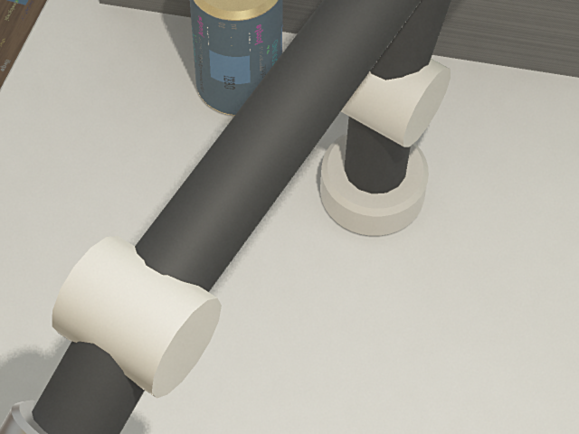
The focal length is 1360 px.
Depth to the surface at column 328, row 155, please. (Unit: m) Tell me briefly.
Around 0.981 m.

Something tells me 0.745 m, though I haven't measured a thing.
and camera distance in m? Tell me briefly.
0.981 m.

